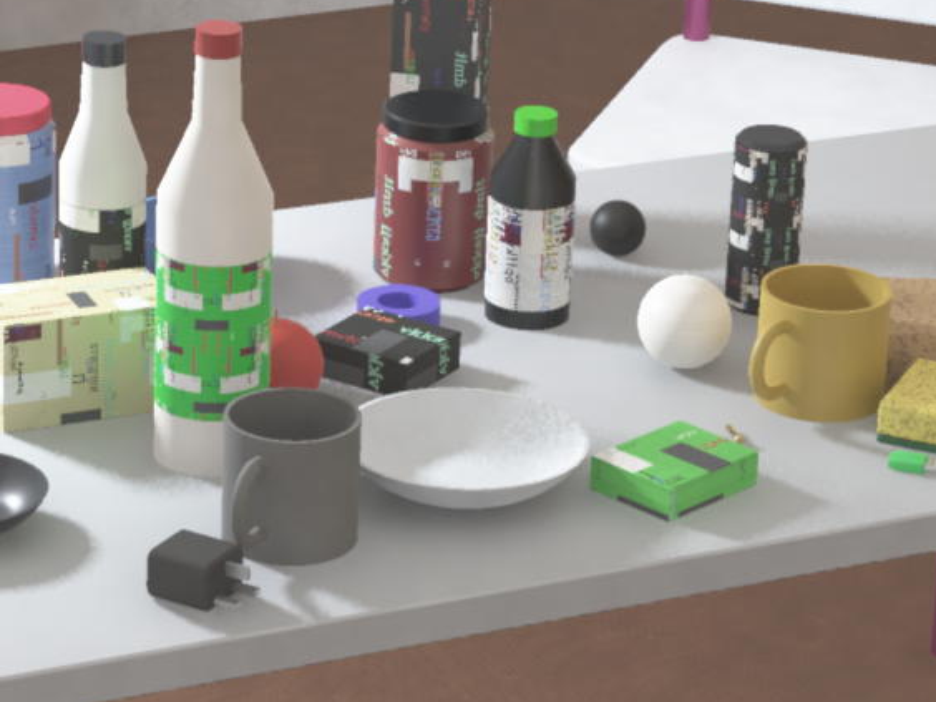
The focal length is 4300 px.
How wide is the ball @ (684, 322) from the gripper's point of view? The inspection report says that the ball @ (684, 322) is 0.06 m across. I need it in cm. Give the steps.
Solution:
Physical size: about 6.0 cm (given)
Answer: 6.0 cm
